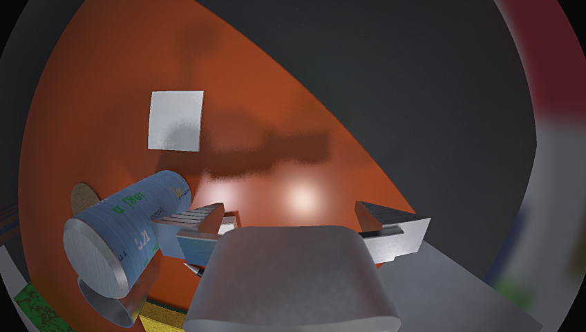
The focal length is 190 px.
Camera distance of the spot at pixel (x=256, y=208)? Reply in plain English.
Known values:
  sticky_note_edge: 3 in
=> Estimated at 8 in.
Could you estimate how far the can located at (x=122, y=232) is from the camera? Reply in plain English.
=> Maybe 3 in.
